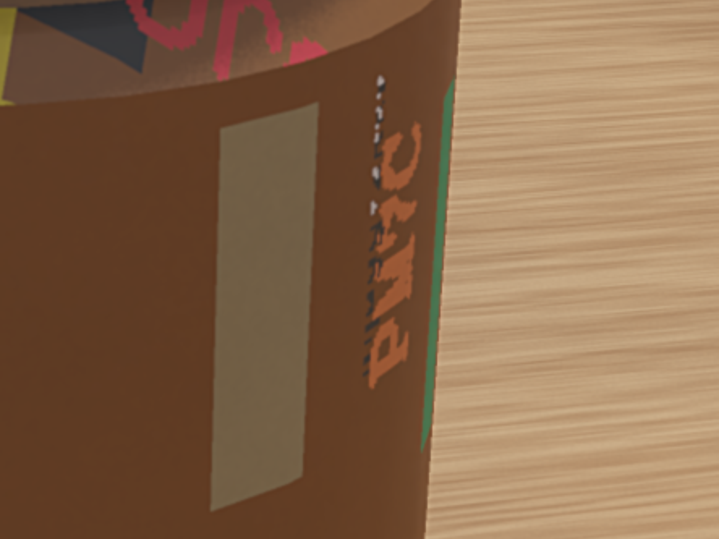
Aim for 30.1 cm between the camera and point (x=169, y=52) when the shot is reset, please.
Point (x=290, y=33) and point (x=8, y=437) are 3.6 cm apart.
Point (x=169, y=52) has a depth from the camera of 18.3 cm.
